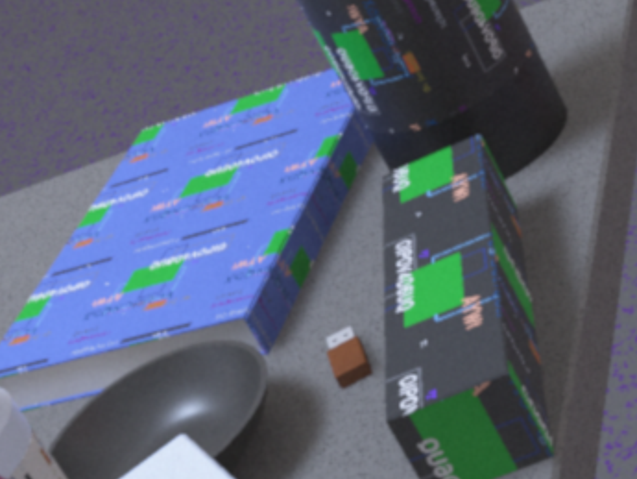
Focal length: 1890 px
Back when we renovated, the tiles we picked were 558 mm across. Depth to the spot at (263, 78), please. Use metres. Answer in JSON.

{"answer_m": 3.399}

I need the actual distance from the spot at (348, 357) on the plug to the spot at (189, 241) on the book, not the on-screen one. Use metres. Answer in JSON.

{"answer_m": 0.161}

